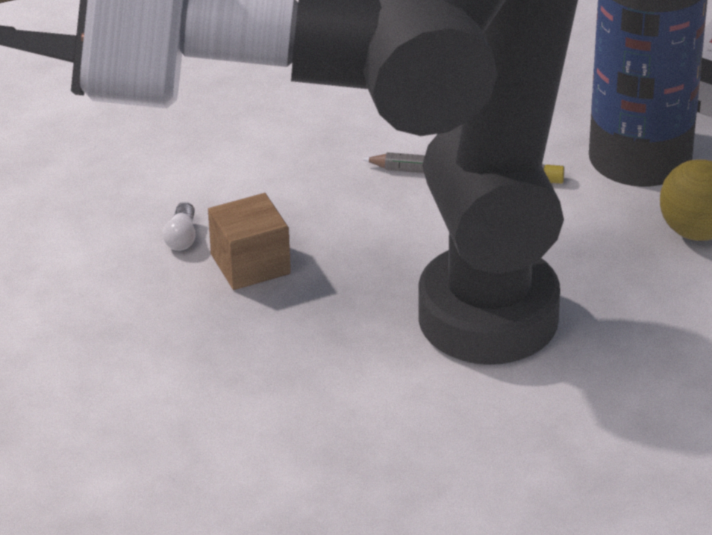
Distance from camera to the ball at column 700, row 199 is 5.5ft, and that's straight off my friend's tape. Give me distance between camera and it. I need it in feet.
5.5ft
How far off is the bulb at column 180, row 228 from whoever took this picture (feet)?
5.6ft
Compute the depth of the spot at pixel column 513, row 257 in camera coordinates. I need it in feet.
5.1ft
